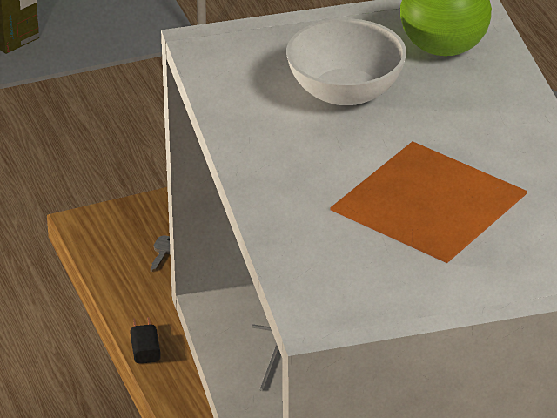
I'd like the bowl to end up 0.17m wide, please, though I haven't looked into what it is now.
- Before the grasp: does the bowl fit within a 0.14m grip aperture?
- yep
